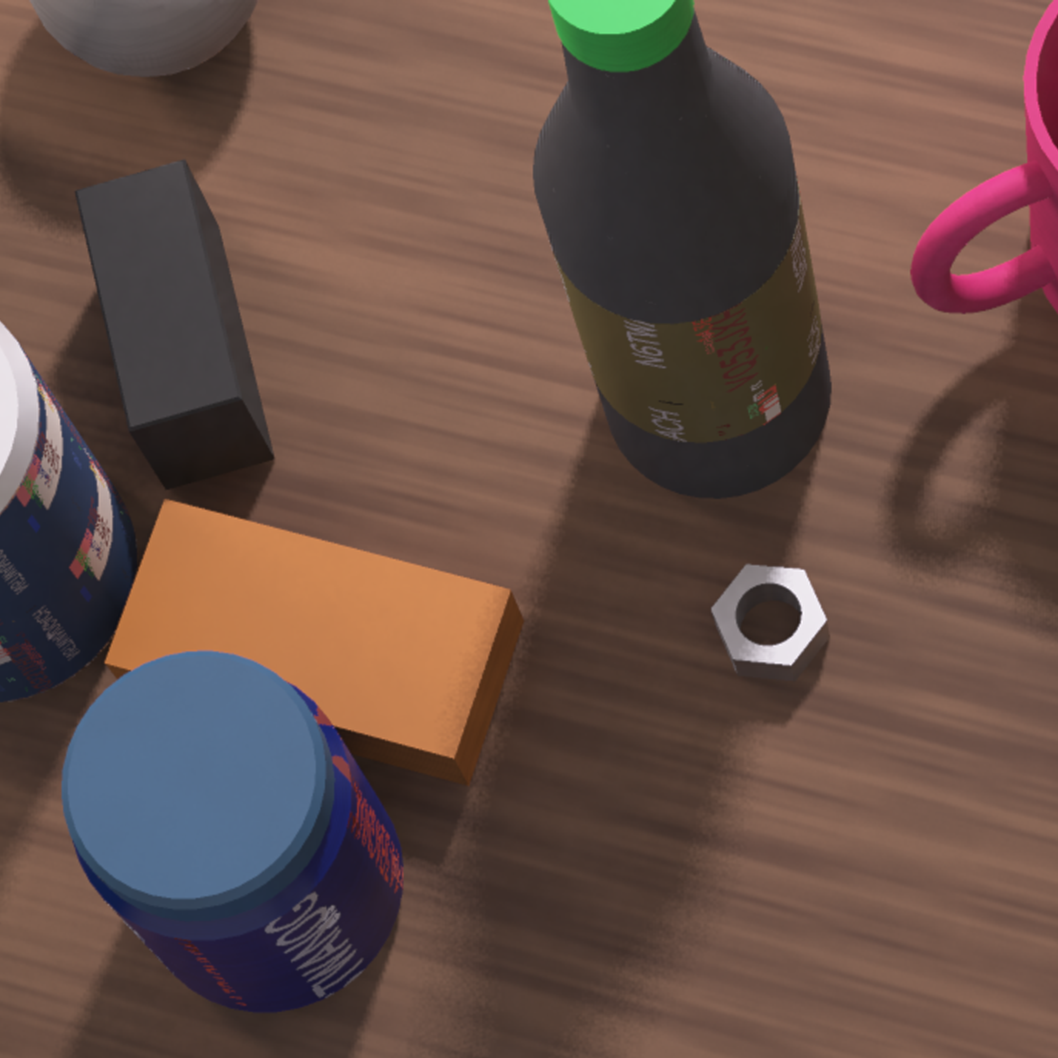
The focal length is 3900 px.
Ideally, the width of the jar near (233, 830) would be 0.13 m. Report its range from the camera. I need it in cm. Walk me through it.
True size ≈ 6.7 cm
Edges: (129, 927), (338, 733)
Size in the image = √((338 - 129)² + (927 - 733)²) = 285 px
Distance = focal length × true size / size in the image = 3900 × 6.7 / 285 = 91.7 cm
